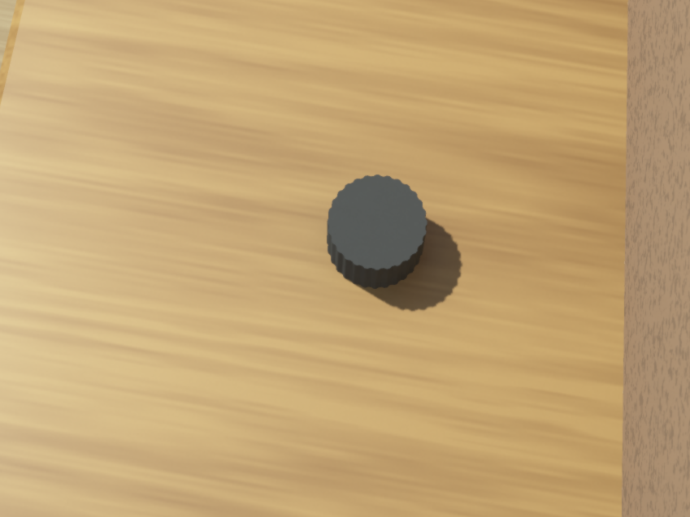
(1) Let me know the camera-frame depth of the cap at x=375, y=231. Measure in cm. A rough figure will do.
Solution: 37 cm
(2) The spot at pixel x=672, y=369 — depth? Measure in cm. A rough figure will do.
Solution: 32 cm
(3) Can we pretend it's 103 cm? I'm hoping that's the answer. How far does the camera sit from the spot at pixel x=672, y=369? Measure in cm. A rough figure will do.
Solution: 32 cm
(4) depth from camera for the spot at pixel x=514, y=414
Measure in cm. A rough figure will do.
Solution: 37 cm
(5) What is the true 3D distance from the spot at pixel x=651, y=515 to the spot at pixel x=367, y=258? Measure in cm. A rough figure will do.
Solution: 7 cm
